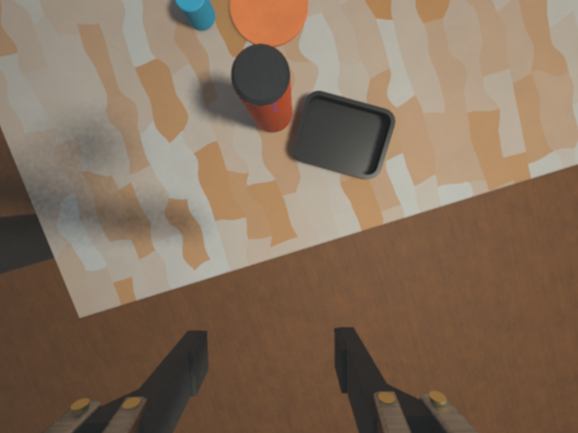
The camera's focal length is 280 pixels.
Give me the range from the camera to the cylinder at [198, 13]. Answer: 13 inches
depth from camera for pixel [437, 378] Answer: 46.9 inches
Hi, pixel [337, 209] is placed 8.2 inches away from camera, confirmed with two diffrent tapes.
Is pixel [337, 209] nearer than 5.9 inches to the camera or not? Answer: no
